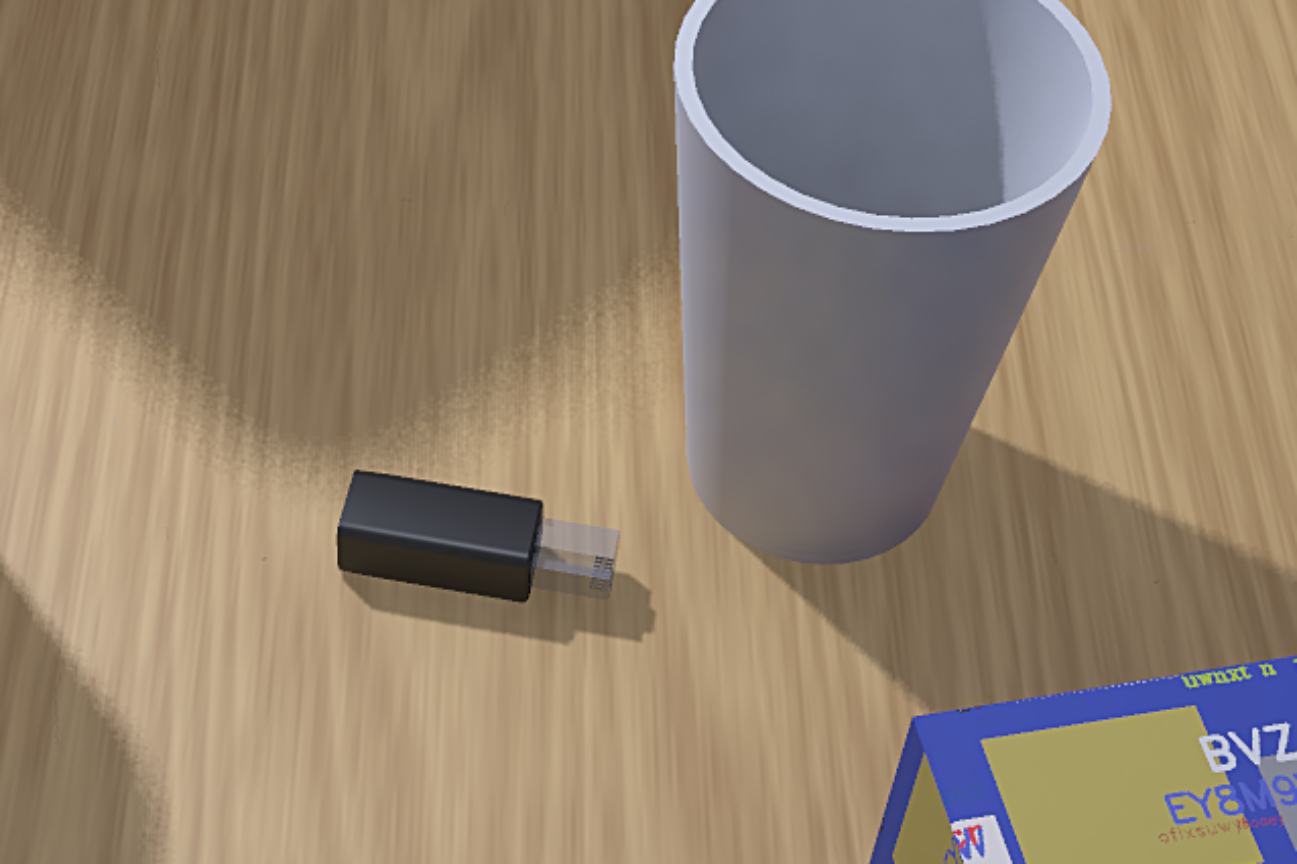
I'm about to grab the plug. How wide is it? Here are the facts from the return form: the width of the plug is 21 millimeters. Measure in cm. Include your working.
Actual size = 2.1 cm (given)
Answer: 2.1 cm
